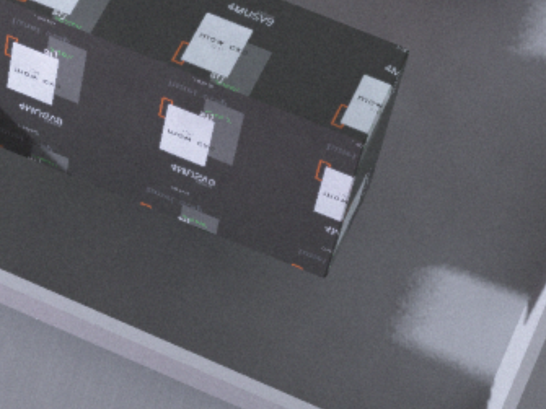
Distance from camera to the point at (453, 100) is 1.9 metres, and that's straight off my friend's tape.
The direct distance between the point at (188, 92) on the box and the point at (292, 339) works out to 0.25 metres.
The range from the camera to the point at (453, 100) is 1.9 metres.
